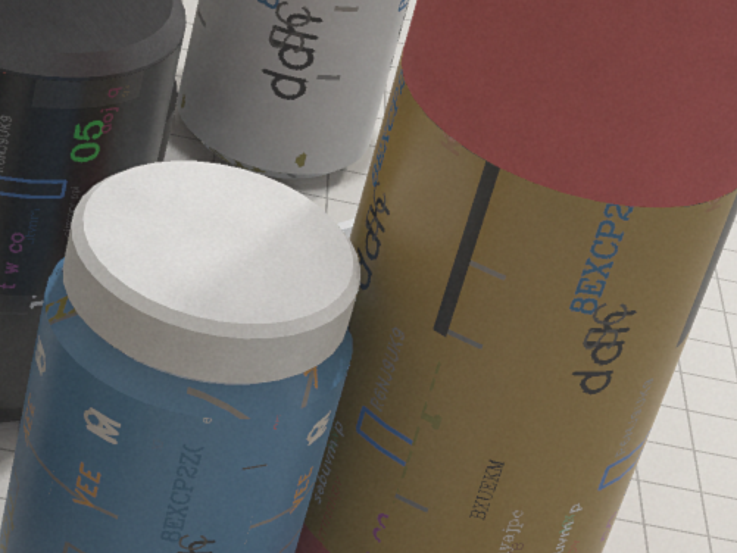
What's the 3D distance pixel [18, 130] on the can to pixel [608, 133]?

roughly 154 mm

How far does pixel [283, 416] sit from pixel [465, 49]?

roughly 80 mm

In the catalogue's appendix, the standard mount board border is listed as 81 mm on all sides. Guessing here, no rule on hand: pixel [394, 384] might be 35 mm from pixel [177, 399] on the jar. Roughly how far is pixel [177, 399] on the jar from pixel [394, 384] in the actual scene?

roughly 55 mm

